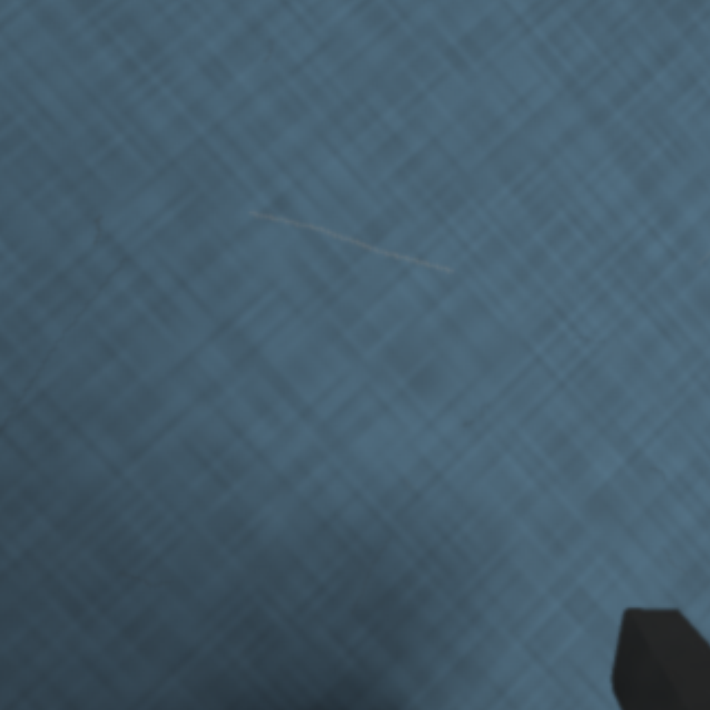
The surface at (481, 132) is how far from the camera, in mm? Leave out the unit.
140
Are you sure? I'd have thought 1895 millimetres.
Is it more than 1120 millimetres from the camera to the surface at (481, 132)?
No
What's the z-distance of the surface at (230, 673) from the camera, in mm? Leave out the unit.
125
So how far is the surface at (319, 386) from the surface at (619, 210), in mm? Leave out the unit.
76
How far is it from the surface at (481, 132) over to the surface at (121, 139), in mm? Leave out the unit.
75
